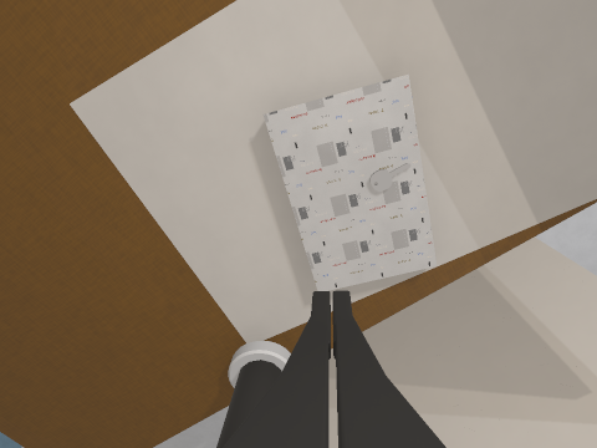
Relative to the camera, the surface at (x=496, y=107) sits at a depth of 12.2 in.
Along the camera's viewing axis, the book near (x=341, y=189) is 13.3 in out.
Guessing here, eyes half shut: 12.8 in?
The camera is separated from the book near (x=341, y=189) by 13.3 in.
